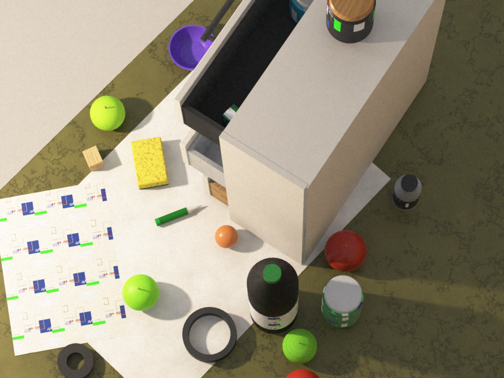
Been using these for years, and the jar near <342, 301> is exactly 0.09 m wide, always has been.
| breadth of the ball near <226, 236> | 0.05 m |
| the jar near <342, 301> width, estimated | 0.09 m |
